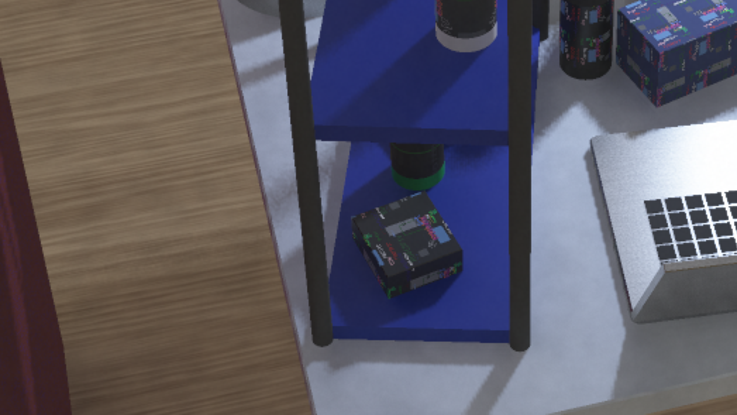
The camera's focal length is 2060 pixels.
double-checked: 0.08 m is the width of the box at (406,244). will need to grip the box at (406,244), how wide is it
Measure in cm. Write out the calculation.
Actual size = 8.0 cm (as stated)
No estimate is needed, so the answer is 8.0 cm.
